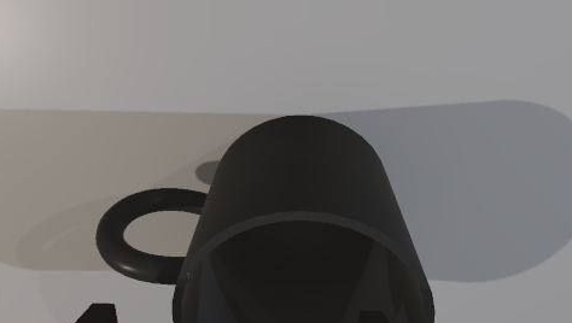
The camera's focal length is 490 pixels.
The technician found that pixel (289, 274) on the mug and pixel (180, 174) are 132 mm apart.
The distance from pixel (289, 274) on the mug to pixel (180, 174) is 132 mm.
